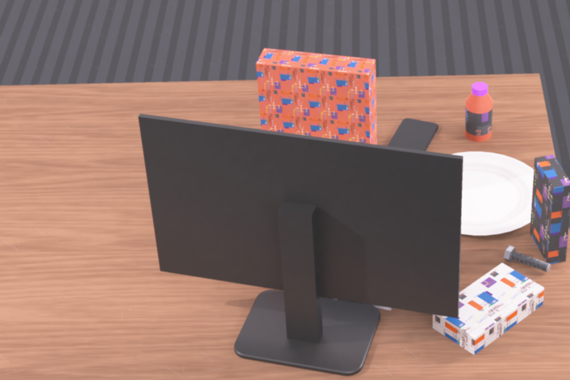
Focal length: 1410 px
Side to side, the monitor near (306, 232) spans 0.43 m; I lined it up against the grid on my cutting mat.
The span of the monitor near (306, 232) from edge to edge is 0.43 m.
